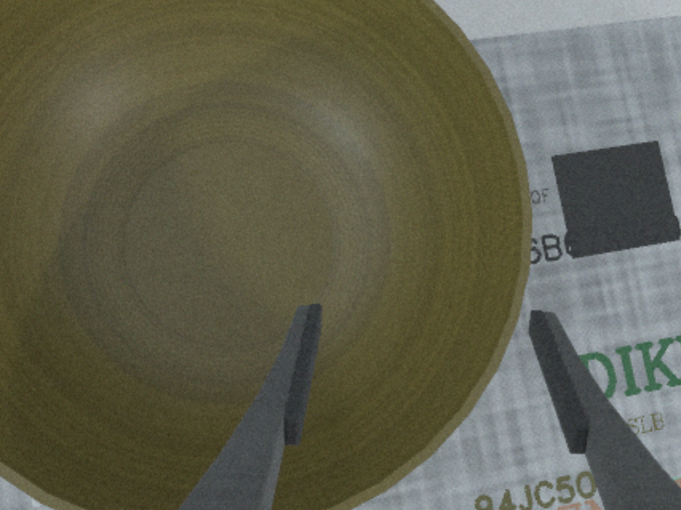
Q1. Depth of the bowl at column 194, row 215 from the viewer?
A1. About 0.276 m.

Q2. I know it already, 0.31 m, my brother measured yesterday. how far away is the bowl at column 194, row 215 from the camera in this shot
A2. 0.31 m.

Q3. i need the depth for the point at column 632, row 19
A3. About 0.351 m.

